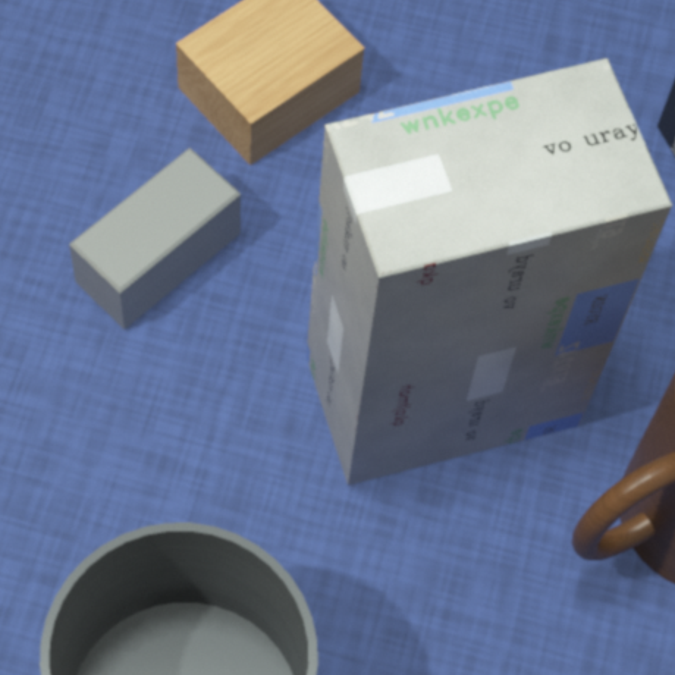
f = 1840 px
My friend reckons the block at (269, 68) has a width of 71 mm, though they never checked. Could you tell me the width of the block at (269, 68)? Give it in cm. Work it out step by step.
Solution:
Depth: about 78.3 cm
Edge pixels: (202, 112), (337, 21)
Size in the image = sqrt((337 - 202)^2 + (112 - 21)^2) = 163 px
True size = depth * size in the image / focal length = 78.3 * 163 / 1840 = 6.9 cm
